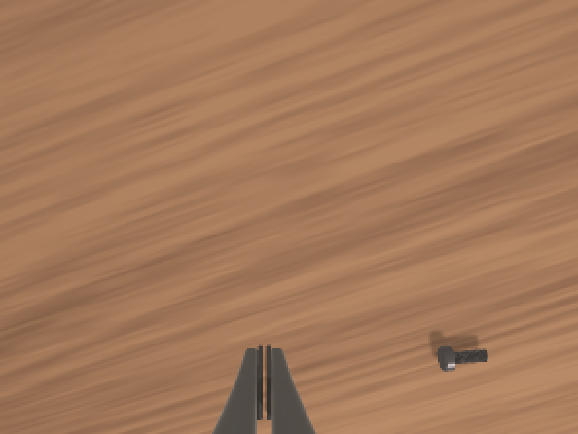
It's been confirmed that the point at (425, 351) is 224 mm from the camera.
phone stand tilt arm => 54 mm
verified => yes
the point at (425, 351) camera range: 224 mm
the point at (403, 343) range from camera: 223 mm
